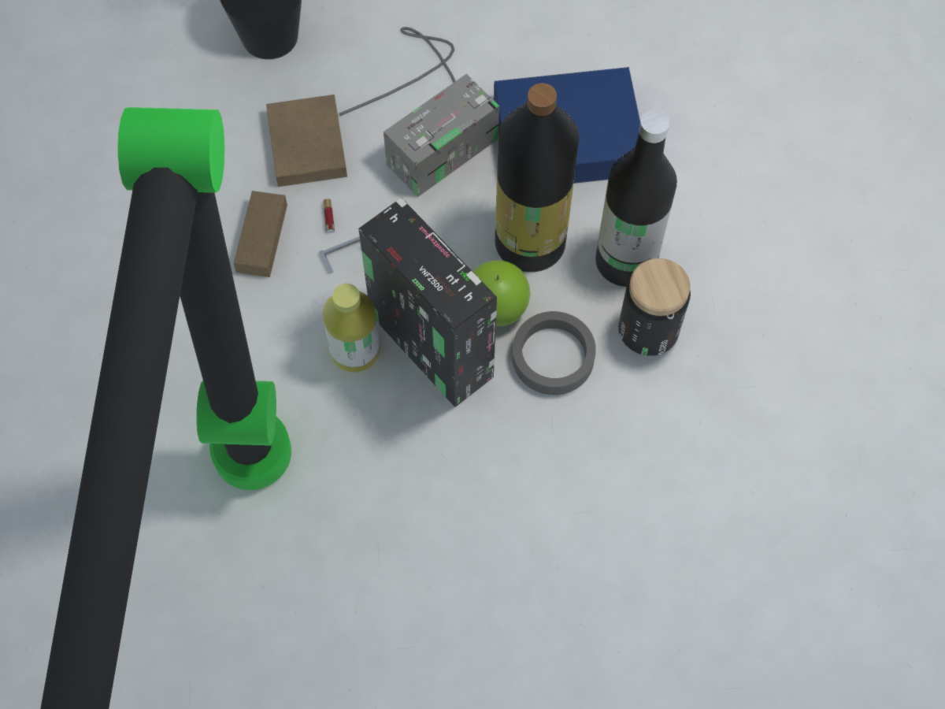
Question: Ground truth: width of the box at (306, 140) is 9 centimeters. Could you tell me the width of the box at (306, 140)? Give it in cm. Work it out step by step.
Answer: True size = 9.0 cm (given)
Answer: 9.0 cm
